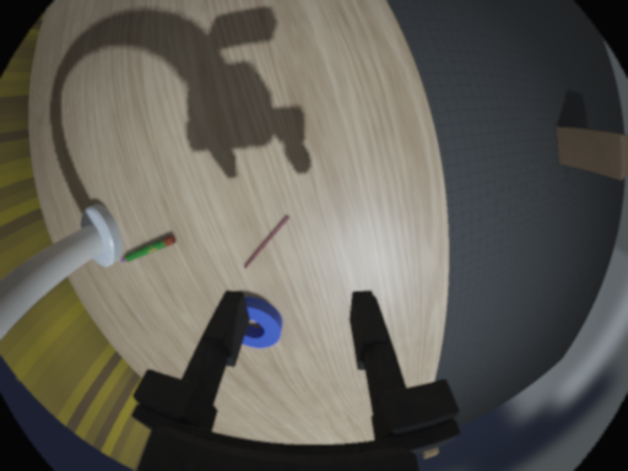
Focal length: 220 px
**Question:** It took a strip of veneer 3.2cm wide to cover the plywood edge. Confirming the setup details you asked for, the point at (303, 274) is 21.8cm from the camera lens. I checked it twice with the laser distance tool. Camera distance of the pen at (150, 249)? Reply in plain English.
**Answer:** 20.1cm.

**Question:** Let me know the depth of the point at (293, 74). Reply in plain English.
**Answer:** The camera is 15cm from the point at (293, 74).

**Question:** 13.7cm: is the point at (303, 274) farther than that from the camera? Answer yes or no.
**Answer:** yes

